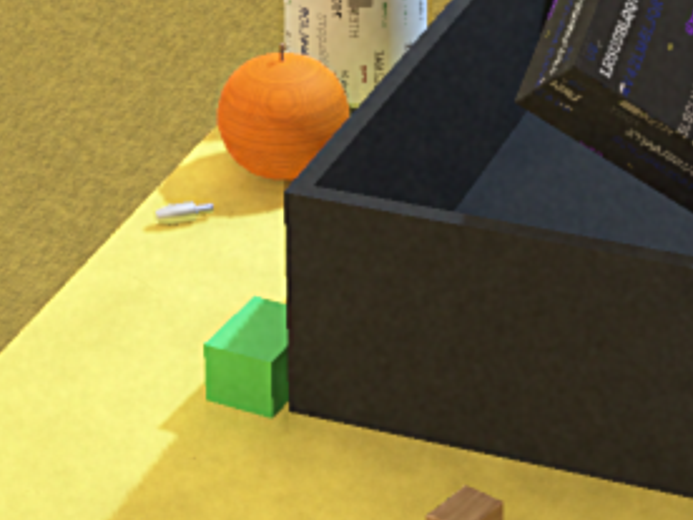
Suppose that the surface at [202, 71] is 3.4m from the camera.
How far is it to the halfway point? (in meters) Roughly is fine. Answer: 1.7m
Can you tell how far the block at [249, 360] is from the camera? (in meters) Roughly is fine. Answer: 1.11m
